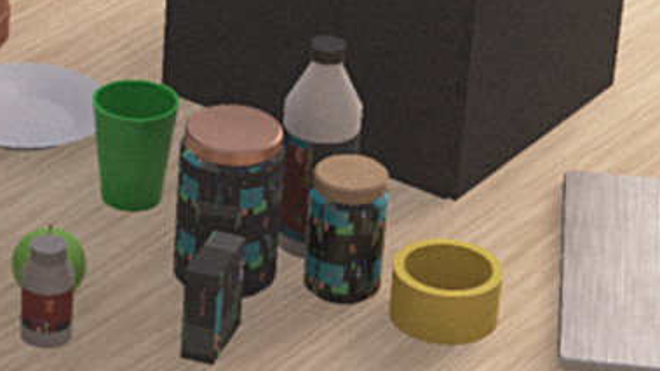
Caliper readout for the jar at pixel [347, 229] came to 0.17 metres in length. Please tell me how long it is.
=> 0.17 metres
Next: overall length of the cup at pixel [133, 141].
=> approx. 0.16 metres
